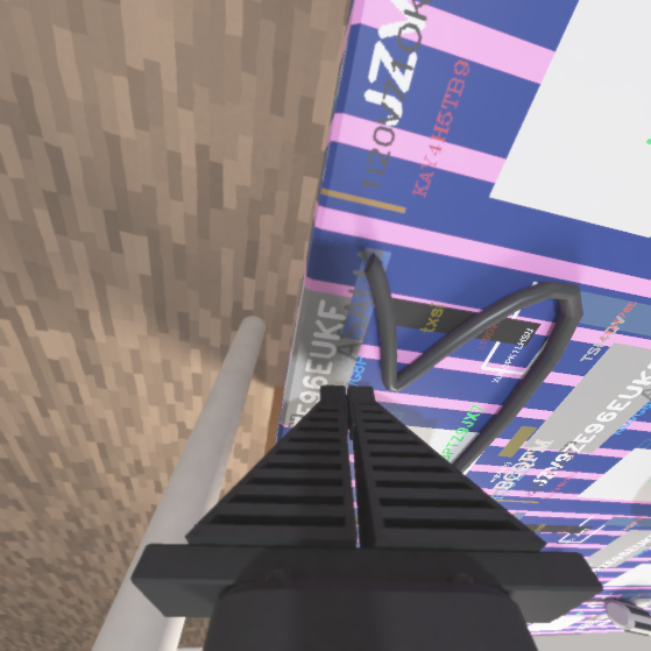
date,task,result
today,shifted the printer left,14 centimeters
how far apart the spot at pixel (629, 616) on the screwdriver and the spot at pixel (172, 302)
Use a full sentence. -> From the spot at pixel (629, 616) on the screwdriver to the spot at pixel (172, 302) it is 112 centimeters.
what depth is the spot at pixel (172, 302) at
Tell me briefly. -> The spot at pixel (172, 302) sits 90.2 centimeters from the camera.
